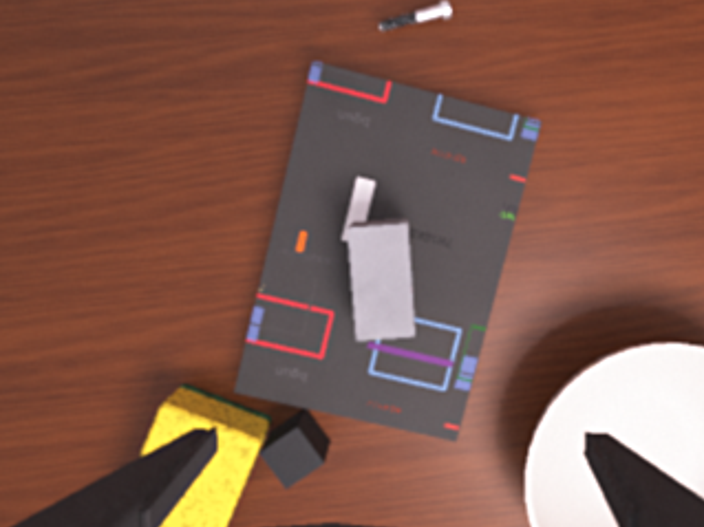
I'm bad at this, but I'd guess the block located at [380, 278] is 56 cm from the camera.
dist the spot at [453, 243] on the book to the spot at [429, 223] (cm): 2.1
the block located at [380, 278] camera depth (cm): 34
